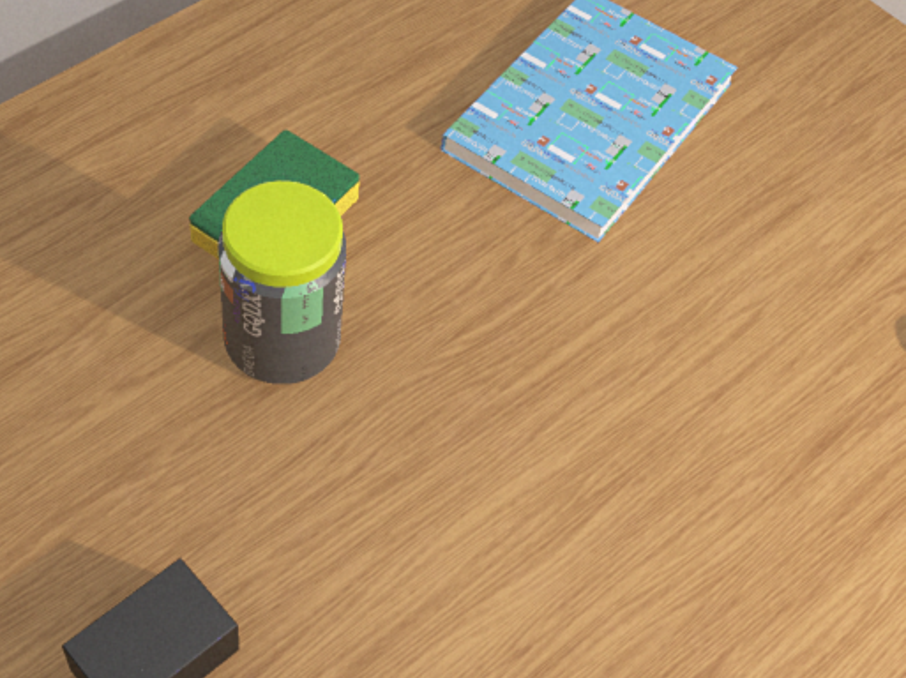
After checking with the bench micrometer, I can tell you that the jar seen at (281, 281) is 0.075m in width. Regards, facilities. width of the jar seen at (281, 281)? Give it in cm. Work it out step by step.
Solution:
True span ≈ 7.5 cm (given)
Answer: 7.5 cm
